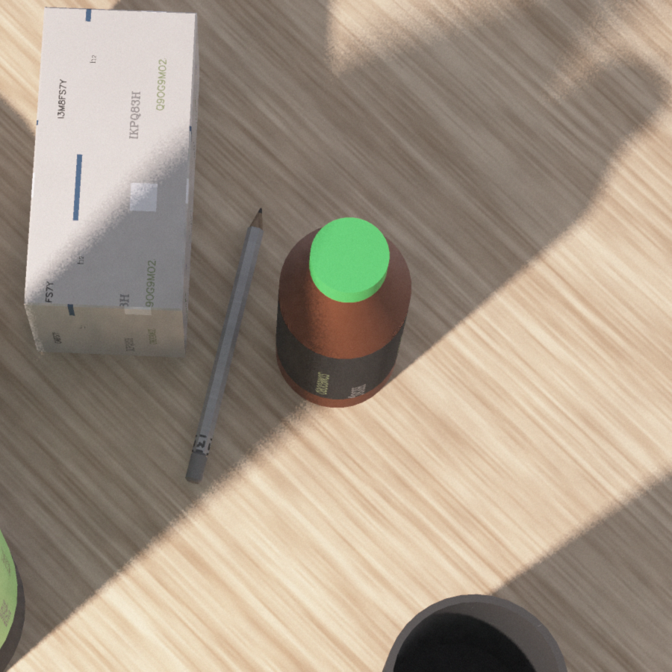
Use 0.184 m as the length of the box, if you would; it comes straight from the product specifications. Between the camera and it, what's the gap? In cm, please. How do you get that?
Actual span ≈ 18.4 cm (your figure)
Edge pixels: (103, 353), (120, 10)
Apparent span = √((120 - 103)² + (353 - 10)²) = 343 px
Focal length ≈ 2490 px
Distance = focal length × actual span / apparent span = 2490 × 18.4 / 343 = 133.6 cm
